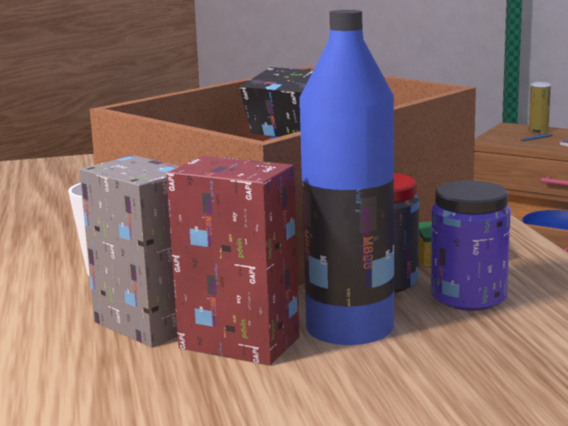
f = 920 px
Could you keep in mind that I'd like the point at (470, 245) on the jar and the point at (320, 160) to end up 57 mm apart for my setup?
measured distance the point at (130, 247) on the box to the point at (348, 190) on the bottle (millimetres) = 214
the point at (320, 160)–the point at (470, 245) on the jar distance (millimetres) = 192
